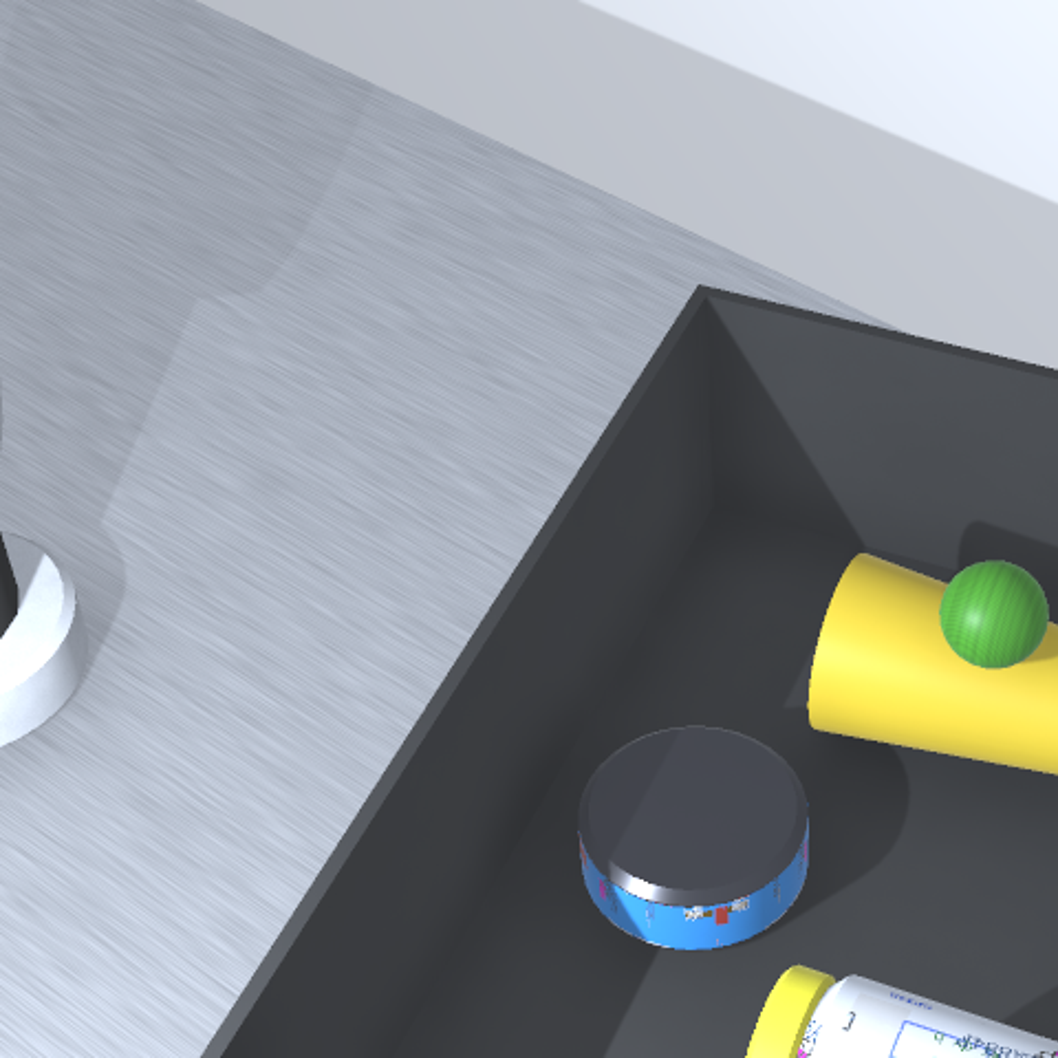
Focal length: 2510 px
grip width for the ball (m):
0.038
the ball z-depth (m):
0.903
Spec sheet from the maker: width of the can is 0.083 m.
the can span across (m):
0.083
